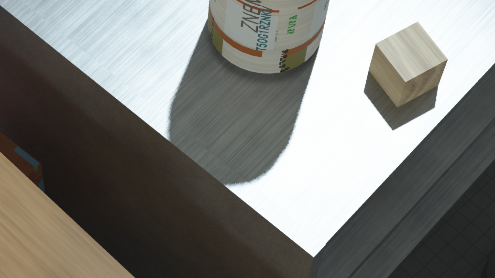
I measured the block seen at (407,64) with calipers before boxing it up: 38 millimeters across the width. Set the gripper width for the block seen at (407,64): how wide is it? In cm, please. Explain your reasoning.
True size ≈ 3.8 cm (given)
There's nothing to calculate: the width is 3.8 cm.
